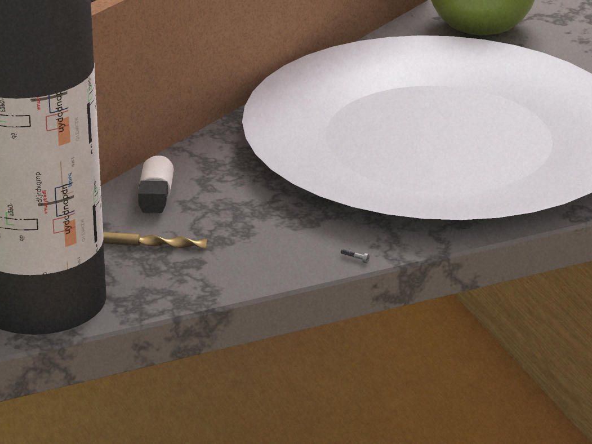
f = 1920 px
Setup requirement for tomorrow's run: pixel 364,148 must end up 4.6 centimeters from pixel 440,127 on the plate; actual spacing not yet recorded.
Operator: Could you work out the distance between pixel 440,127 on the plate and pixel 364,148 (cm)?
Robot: 6.1 centimeters
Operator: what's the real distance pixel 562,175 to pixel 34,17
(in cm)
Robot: 39.4 centimeters
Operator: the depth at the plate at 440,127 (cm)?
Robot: 130 centimeters
